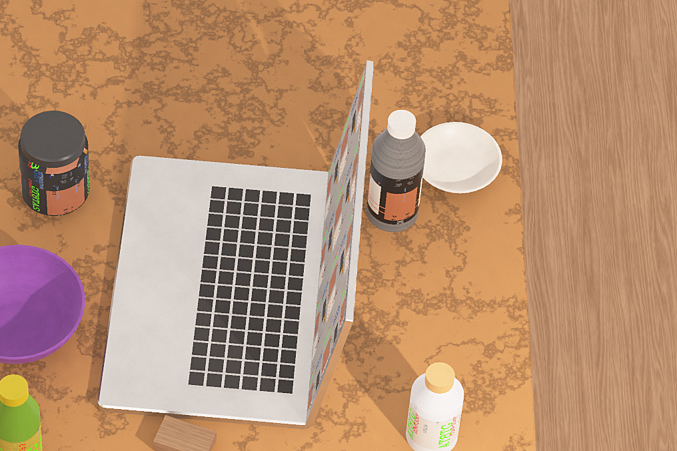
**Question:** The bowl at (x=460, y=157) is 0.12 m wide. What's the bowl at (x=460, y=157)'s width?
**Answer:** 0.12 m

